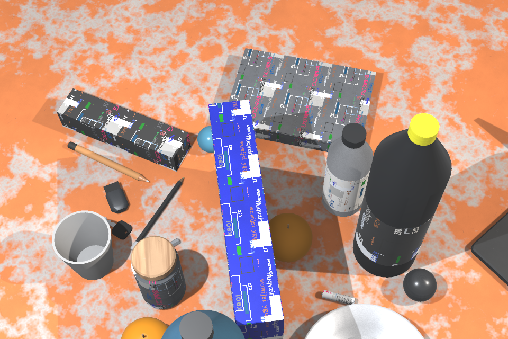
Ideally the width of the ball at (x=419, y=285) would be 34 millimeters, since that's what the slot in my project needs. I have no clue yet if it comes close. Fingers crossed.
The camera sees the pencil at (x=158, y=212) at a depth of 1077 millimeters.
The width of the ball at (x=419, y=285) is 42 millimeters.
